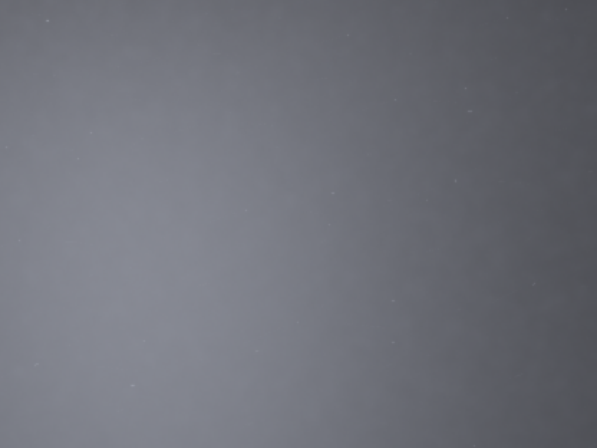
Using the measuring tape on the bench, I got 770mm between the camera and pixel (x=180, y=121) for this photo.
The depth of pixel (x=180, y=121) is 770mm.
